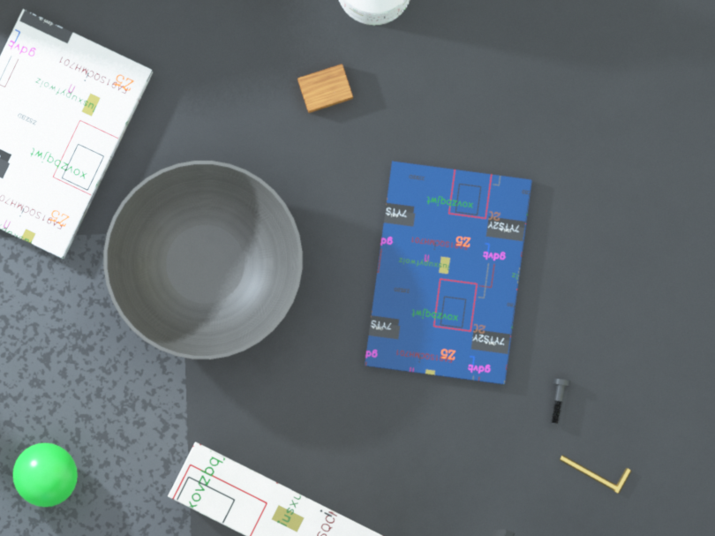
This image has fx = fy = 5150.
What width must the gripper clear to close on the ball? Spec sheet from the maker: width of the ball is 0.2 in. That 0.2 in doesn't fit this picture. I'd estimate 0.2 ft.
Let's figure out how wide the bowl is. 0.6 ft.
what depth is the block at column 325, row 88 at 15.1 ft.
